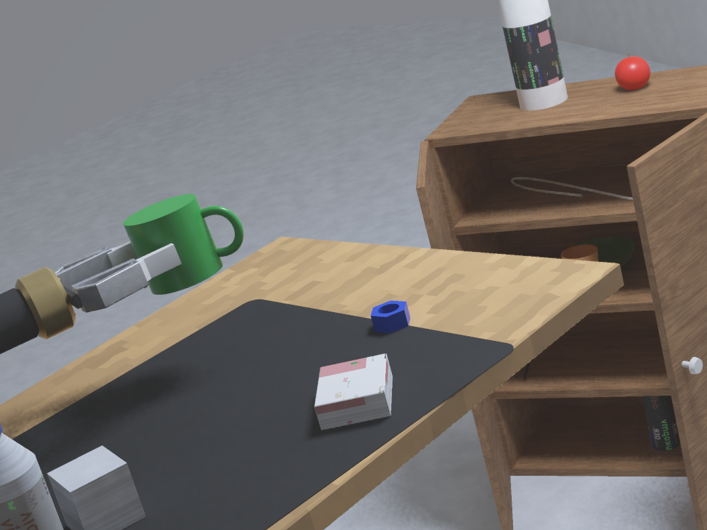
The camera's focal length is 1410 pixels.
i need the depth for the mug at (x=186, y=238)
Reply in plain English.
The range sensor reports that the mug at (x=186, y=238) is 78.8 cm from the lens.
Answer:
The mug at (x=186, y=238) has a depth from the camera of 78.8 cm.
